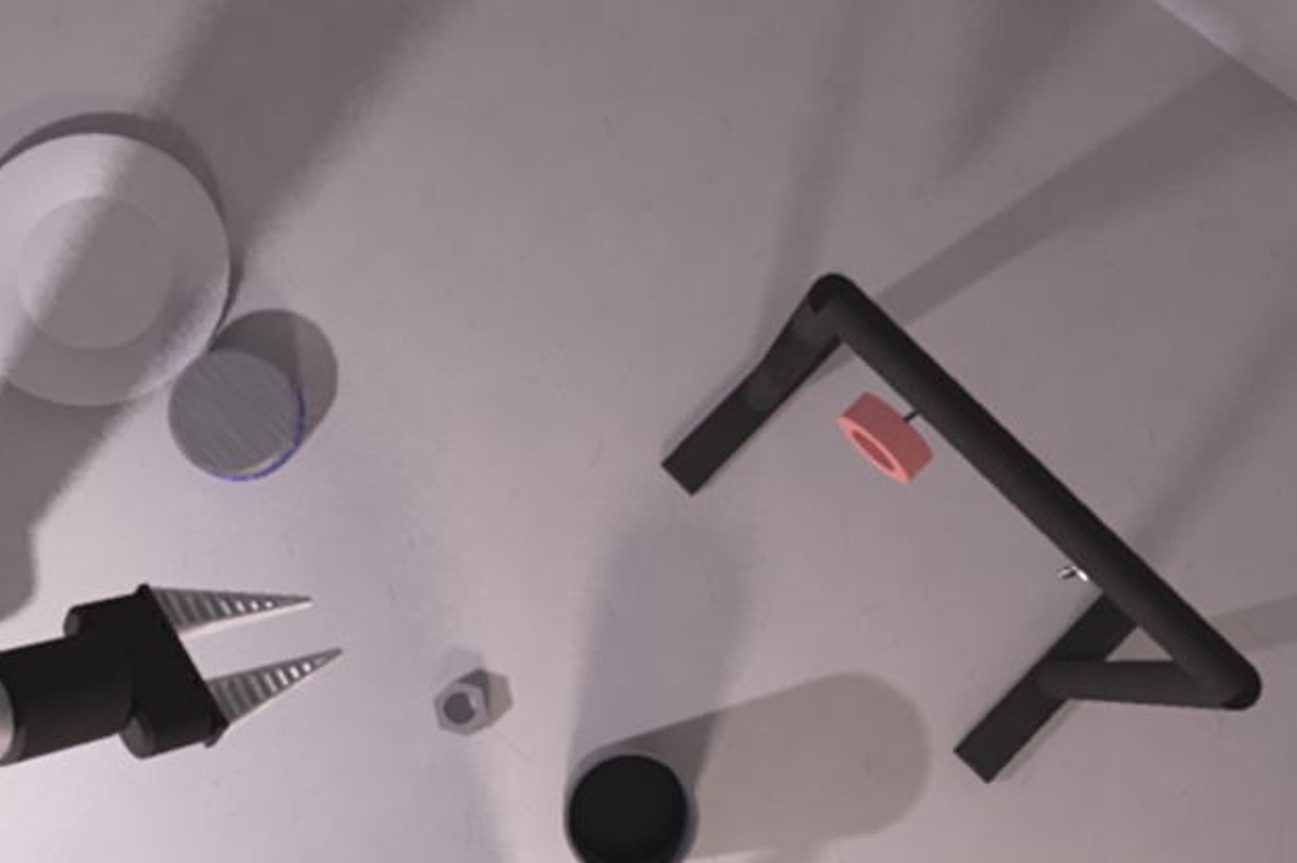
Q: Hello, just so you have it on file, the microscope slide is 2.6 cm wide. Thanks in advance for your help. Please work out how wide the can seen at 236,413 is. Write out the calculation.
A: Distance: about 118.7 cm
Endpoints: (169, 414), (303, 414)
Size in the image = 303 - 169 = 134 px
Focal length: about 1840 px
Physical size = distance * size in the image / focal length = 118.7 * 134 / 1840 = 8.6 cm
